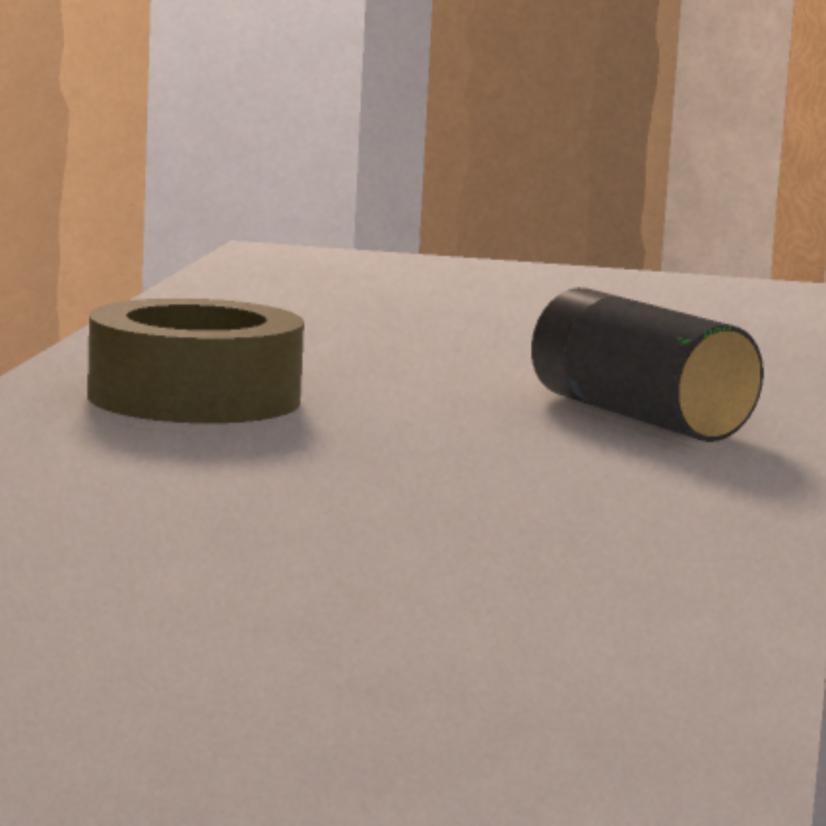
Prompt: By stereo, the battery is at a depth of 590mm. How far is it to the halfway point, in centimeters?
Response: 29.5 centimetres

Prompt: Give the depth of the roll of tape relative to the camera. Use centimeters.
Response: about 58.8 centimetres

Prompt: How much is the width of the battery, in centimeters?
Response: about 3 centimetres

